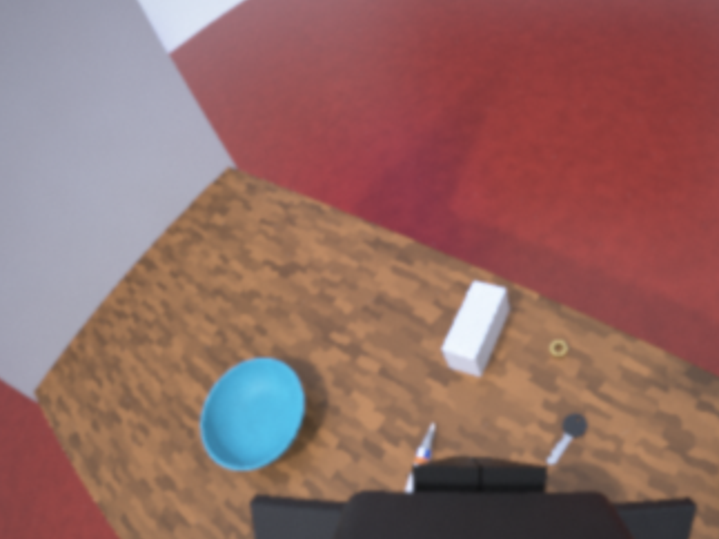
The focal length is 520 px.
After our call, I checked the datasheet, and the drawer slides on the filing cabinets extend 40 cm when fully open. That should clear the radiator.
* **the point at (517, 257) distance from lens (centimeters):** 164.7
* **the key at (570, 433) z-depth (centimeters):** 42.1
